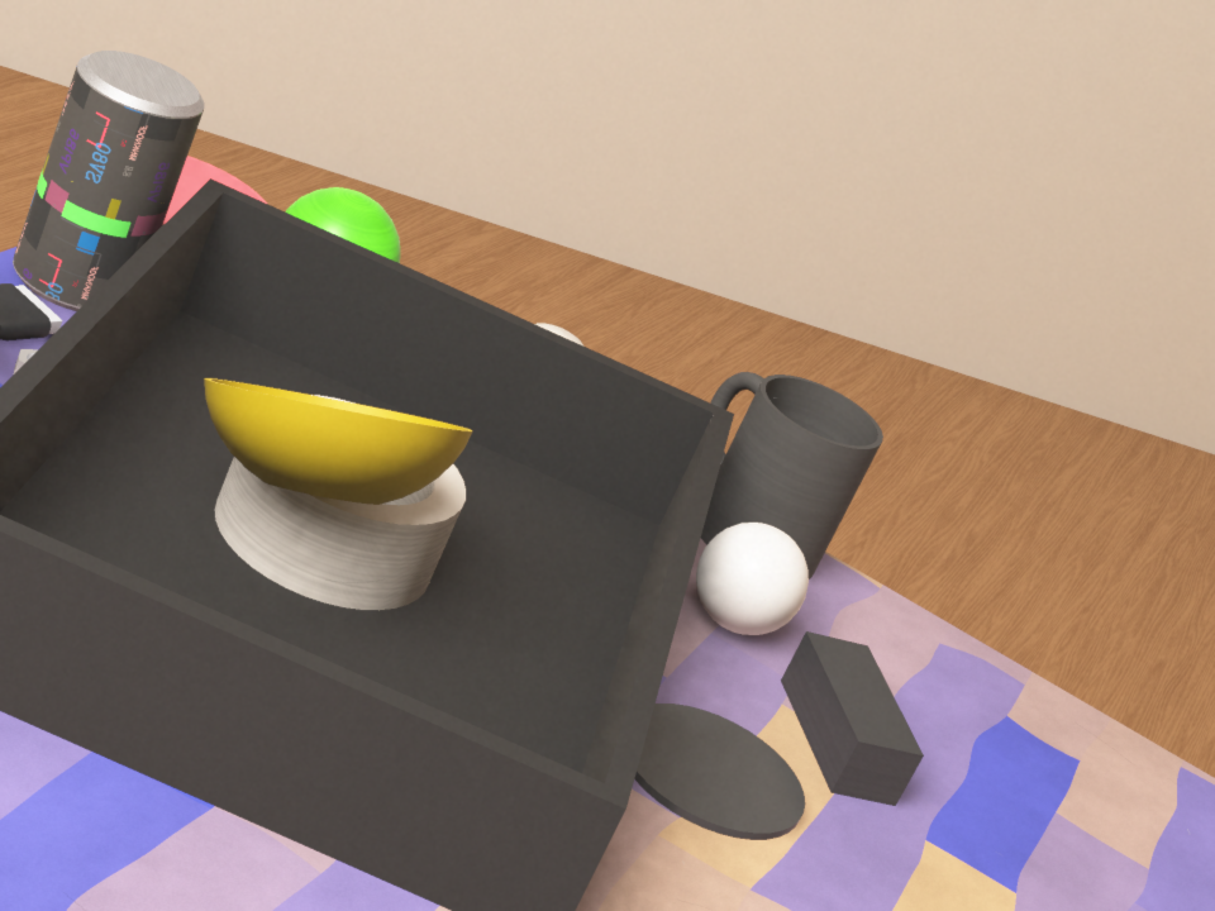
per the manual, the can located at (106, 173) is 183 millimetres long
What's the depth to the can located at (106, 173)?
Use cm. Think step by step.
Physical span ~ 18.3 cm (given)
Edges: (66, 308), (149, 60)
Span in the image = sqrt((149 - 66)**2 + (308 - 60)**2) = 262 px
Focal length ~ 2520 px
Depth = focal length * physical span / span in the image = 2520 * 18.3 / 262 = 176.0 cm
